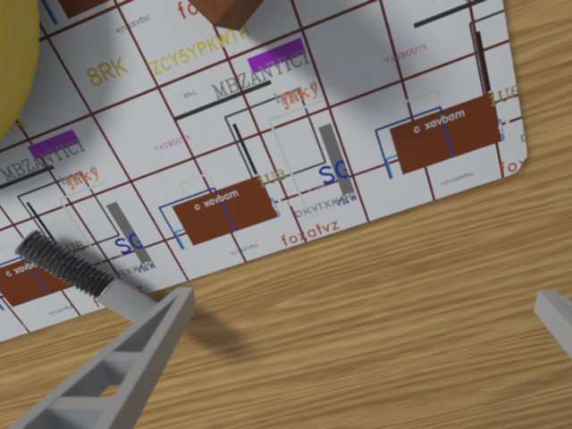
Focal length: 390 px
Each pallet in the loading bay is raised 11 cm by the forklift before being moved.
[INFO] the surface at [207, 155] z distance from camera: 25.5 cm.
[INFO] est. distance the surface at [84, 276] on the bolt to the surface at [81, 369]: 21.2 cm.
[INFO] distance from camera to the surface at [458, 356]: 30.5 cm.
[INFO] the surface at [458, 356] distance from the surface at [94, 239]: 28.7 cm.
